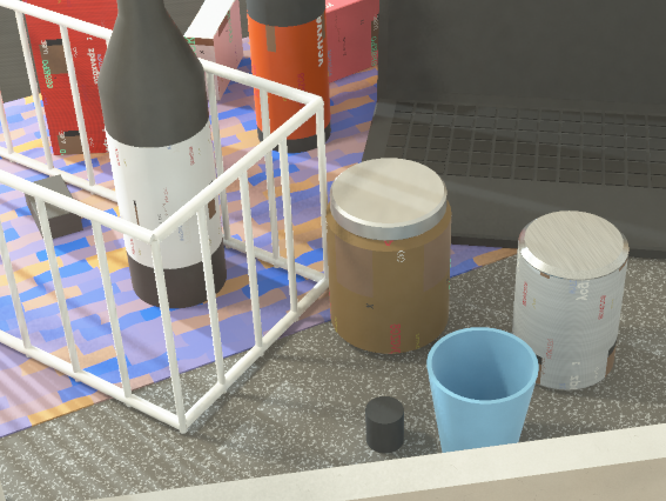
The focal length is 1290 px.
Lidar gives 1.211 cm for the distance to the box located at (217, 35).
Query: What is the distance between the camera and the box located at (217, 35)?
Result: 1.211 cm can't be right. It looks like about 1.211 meters.
